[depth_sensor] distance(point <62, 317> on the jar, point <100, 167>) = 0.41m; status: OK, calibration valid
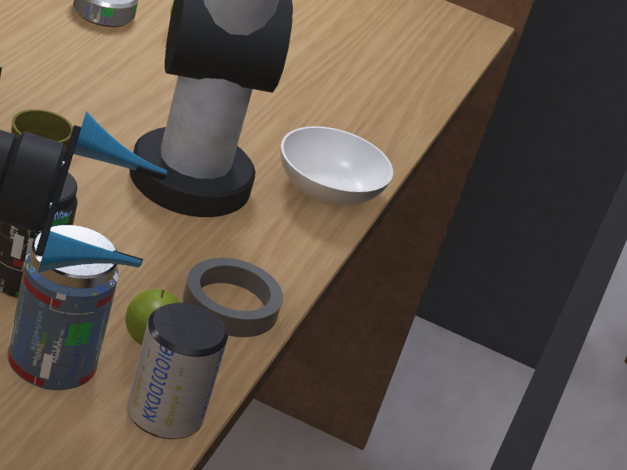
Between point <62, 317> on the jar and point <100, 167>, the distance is 0.41m.
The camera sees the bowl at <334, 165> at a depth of 1.85m.
